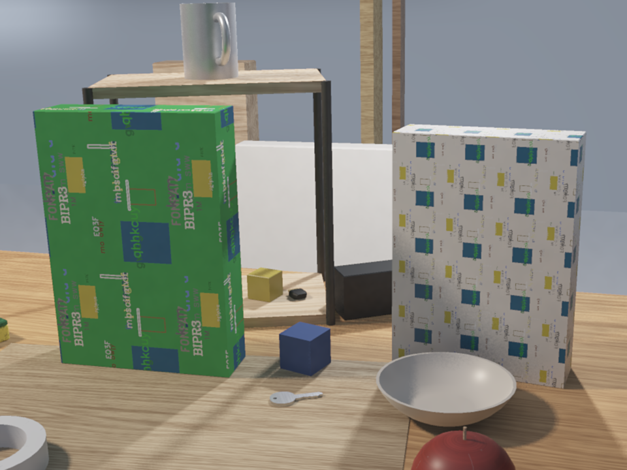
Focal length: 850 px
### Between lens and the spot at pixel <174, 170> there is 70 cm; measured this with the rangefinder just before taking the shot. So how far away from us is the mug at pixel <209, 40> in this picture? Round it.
82 cm

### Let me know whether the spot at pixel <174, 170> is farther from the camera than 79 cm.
no

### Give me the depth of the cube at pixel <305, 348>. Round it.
74 cm

